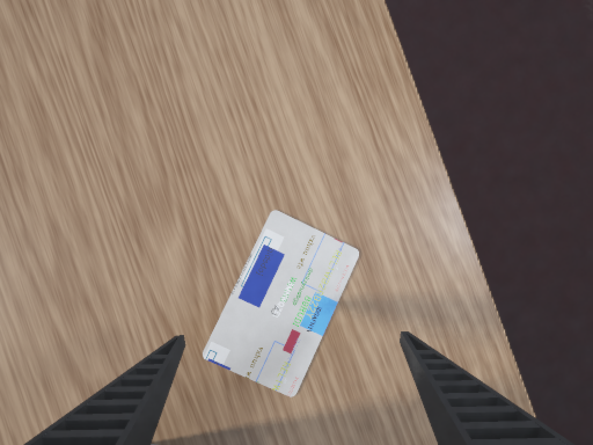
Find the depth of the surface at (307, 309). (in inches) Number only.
6.8

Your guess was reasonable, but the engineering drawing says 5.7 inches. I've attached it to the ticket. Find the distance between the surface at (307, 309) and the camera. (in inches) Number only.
5.7

